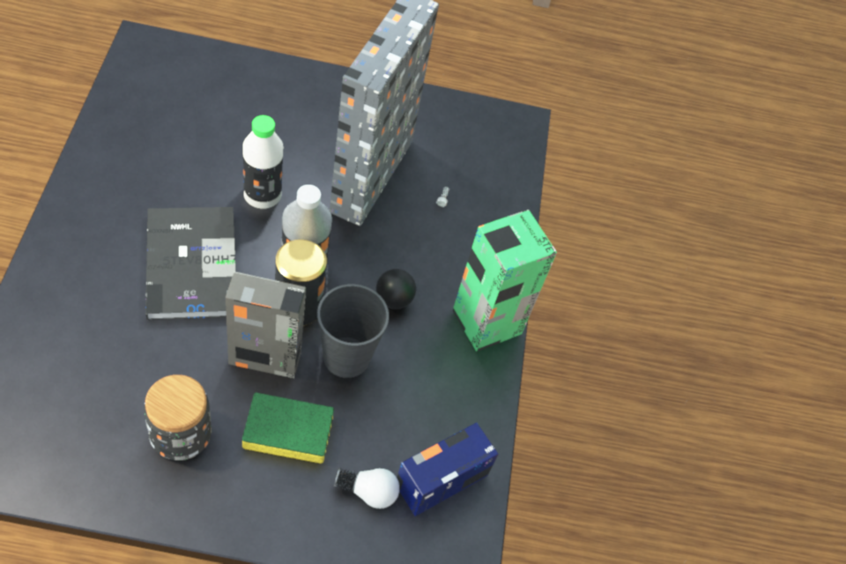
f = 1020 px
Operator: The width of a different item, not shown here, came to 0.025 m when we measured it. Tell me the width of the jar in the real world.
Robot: 0.07 m.
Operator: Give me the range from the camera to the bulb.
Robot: 1.25 m.
